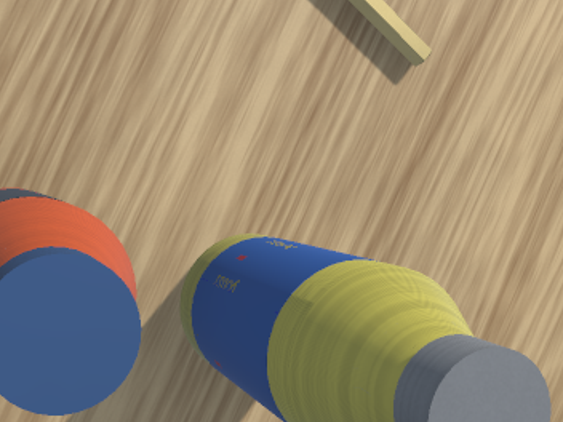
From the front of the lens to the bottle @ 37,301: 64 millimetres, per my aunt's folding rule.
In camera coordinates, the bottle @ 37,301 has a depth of 64 millimetres.
